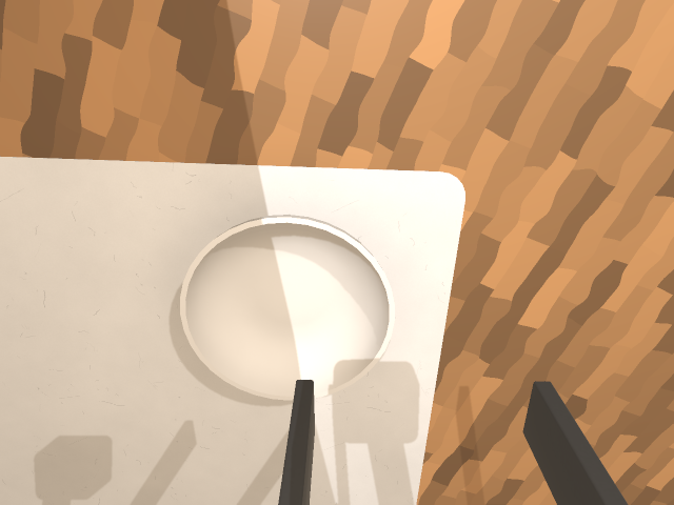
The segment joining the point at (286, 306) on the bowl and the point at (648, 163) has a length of 22 cm.
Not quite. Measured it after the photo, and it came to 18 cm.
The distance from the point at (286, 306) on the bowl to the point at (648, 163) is 18 cm.
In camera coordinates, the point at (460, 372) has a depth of 25 cm.
